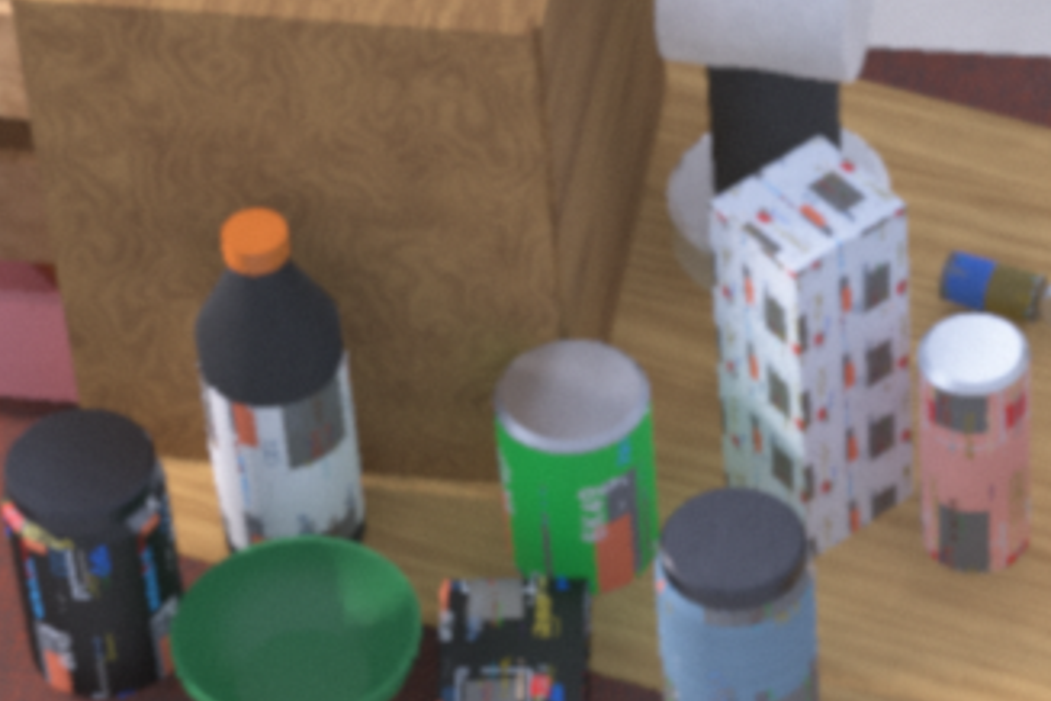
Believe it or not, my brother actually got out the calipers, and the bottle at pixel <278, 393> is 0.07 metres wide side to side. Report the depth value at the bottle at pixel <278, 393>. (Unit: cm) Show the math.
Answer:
Physical size = 7.0 cm (as stated)
Endpoints: (205, 390), (345, 370)
Size in the image = sqrt((345 - 205)^2 + (390 - 370)^2) = 141 px
Focal length ≈ 5770 px
Distance from the camera = focal length * physical size / size in the image = 5770 * 7.0 / 141 = 286.5 cm
